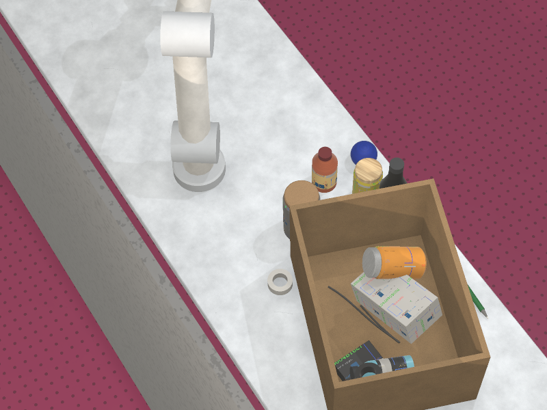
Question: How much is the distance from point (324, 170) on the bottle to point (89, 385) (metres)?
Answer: 1.02

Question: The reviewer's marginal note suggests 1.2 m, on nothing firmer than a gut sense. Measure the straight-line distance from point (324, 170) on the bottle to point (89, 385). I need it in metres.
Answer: 1.02

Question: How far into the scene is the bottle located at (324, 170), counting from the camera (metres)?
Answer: 2.65

